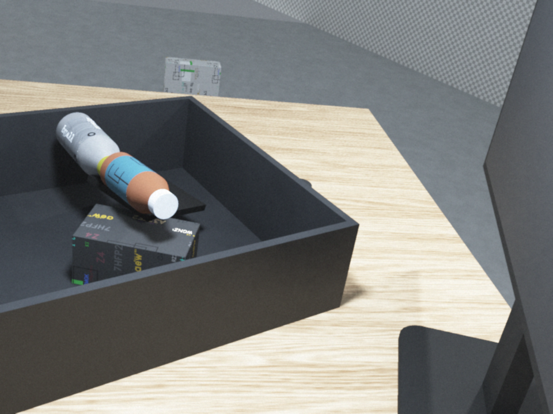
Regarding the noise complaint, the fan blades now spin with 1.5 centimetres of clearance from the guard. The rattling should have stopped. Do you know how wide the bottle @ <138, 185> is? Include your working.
Distance from the camera ≈ 78.7 cm
Edges: (128, 202), (151, 170)
Size in the image = sqrt((151 - 128)^2 + (202 - 170)^2) = 39 px
Focal length ≈ 700 px
Actual size = distance from the camera * size in the image / focal length = 78.7 * 39 / 700 = 4.4 cm
